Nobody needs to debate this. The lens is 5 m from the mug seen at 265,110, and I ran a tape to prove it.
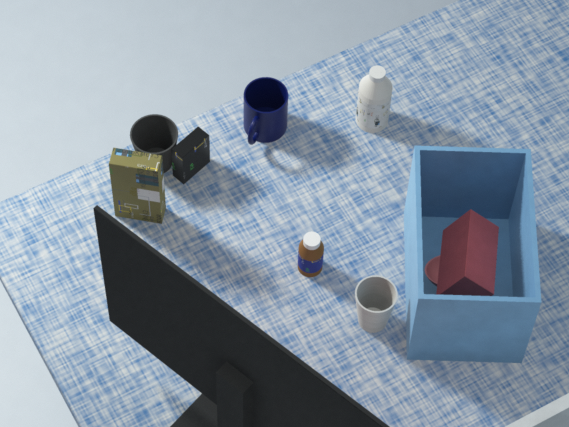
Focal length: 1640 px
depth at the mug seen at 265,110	5 m
